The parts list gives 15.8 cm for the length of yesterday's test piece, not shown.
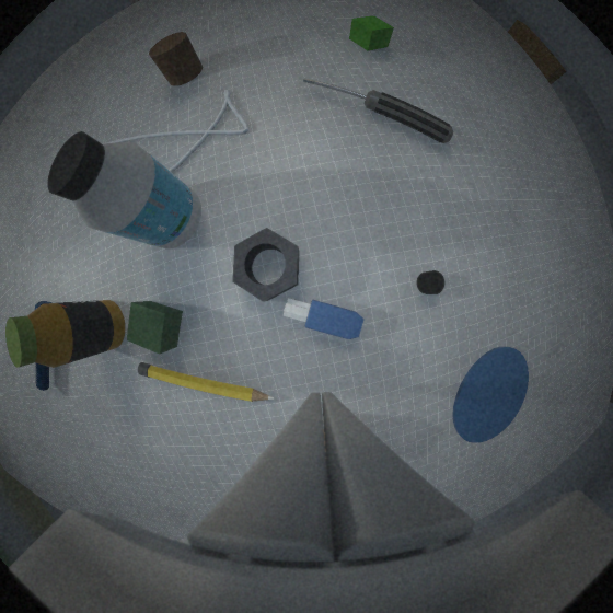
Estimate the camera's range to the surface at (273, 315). around 16.4 cm
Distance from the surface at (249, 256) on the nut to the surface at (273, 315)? around 4.3 cm
